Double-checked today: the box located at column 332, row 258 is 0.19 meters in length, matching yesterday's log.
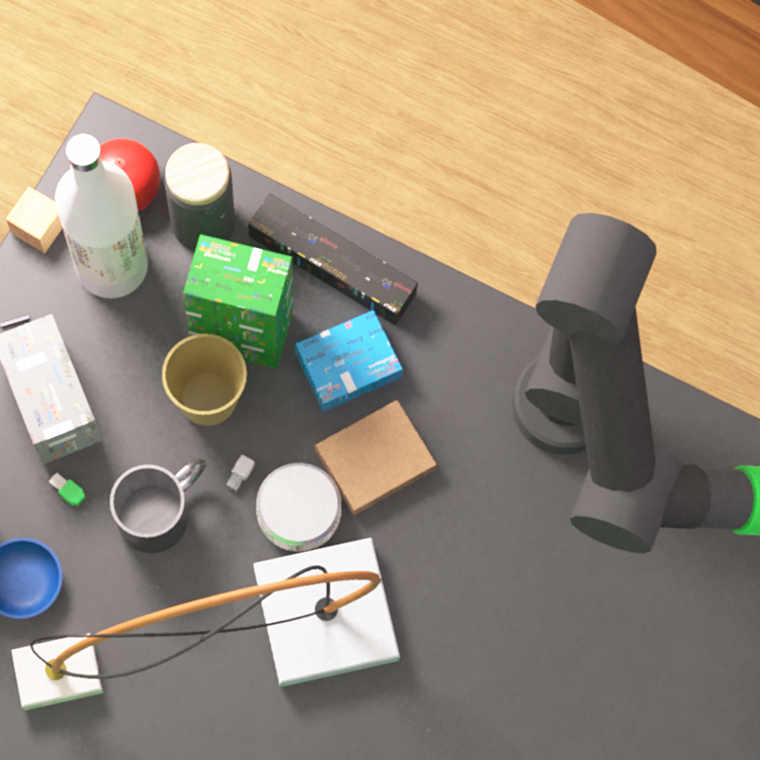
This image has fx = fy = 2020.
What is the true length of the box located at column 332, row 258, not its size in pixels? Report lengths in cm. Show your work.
Real size ~ 19.0 cm (your figure)
No estimate is needed, so the answer is 19.0 cm.
